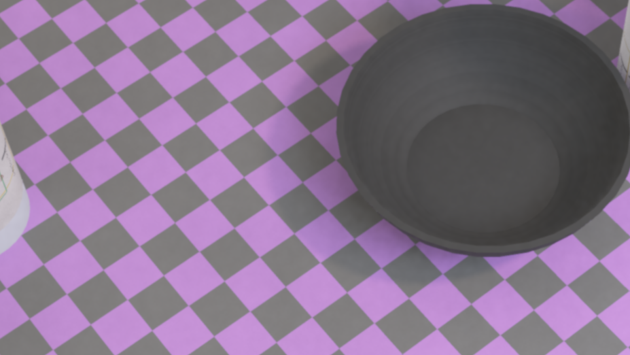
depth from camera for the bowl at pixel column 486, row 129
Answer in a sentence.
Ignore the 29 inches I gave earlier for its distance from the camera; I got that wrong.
The depth at the bowl at pixel column 486, row 129 is 27 inches.
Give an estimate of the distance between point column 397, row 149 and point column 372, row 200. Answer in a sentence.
From point column 397, row 149 to point column 372, row 200 it is 2 inches.
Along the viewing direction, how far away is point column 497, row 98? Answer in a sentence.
The depth at point column 497, row 98 is 28 inches.
